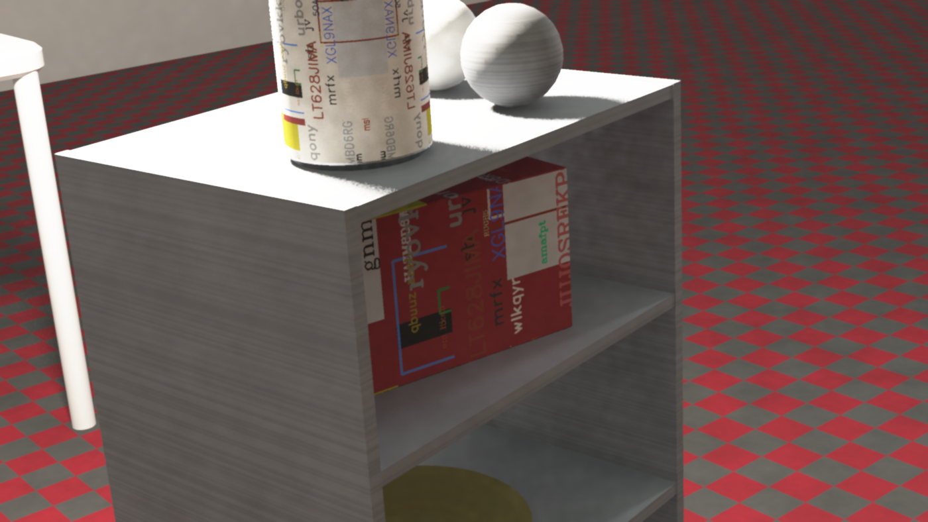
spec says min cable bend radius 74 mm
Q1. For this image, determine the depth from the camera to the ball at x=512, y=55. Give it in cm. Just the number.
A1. 71.9

